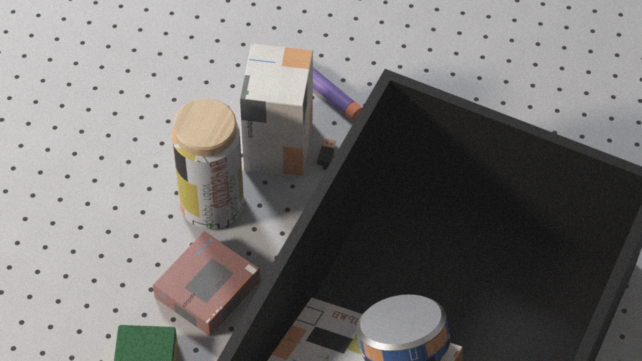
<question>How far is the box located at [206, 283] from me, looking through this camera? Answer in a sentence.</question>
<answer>The box located at [206, 283] has a depth from the camera of 1.64 meters.</answer>
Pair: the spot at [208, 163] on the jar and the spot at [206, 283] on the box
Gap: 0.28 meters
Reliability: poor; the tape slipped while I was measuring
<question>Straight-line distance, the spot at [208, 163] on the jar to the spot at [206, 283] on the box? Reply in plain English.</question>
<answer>Straight-line distance, the spot at [208, 163] on the jar to the spot at [206, 283] on the box: 0.13 meters.</answer>
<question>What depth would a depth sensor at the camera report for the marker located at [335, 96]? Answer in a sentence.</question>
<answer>The depth at the marker located at [335, 96] is 1.78 meters.</answer>
